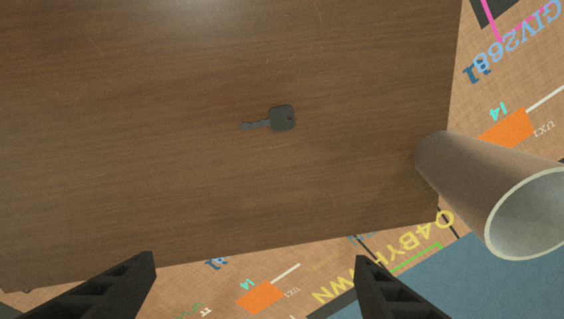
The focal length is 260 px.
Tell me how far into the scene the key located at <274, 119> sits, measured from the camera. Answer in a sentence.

The key located at <274, 119> is at a depth of 22.2 centimetres.

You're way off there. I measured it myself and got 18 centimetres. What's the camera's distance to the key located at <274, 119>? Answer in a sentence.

The depth of the key located at <274, 119> is 18 centimetres.

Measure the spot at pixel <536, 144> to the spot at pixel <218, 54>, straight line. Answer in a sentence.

The spot at pixel <536, 144> and the spot at pixel <218, 54> are 25.4 centimetres apart.

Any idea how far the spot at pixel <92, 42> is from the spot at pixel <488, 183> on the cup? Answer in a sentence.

In the real scene, the spot at pixel <488, 183> on the cup and the spot at pixel <92, 42> are separated by 23.3 centimetres, point to point.

